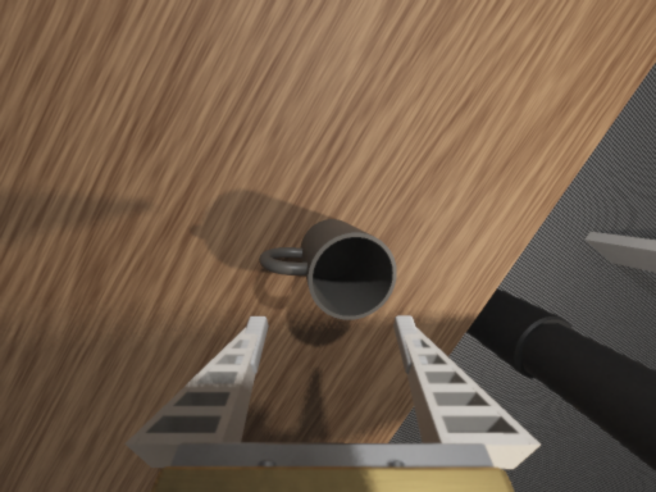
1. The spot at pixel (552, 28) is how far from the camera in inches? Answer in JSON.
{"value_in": 10.1}
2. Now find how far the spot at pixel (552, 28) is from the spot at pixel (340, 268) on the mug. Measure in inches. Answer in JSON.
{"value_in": 12.9}
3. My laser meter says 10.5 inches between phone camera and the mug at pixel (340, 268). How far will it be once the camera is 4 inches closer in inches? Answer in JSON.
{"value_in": 6.5}
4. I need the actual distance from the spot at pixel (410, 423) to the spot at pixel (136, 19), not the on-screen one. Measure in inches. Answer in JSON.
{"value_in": 56.8}
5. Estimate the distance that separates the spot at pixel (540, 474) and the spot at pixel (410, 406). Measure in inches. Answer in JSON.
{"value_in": 70.4}
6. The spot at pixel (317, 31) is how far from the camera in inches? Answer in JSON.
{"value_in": 8.7}
